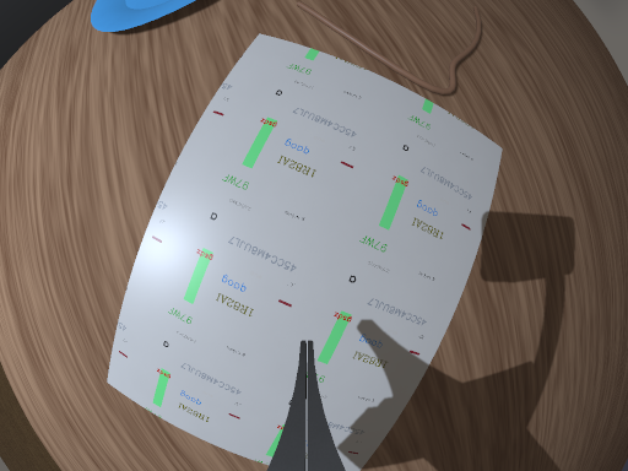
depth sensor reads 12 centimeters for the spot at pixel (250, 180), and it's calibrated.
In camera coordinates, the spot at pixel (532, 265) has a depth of 12.7 centimeters.
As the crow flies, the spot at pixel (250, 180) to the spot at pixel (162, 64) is 10 centimeters.
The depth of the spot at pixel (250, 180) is 12 centimeters.
